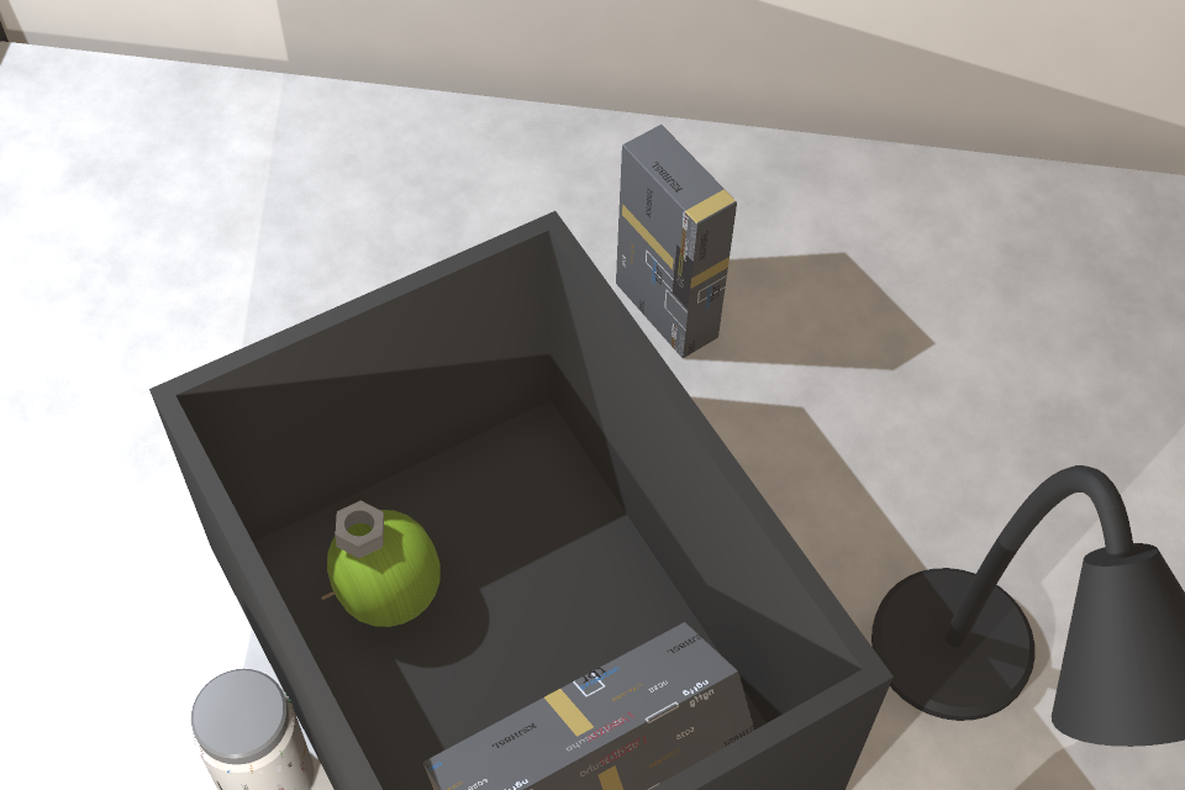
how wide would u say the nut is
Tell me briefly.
Close to 1.3 inches.
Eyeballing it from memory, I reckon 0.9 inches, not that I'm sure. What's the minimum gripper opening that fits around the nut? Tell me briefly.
Roughly 1.3 inches.
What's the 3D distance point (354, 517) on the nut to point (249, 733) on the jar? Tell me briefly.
Roughly 7 inches.
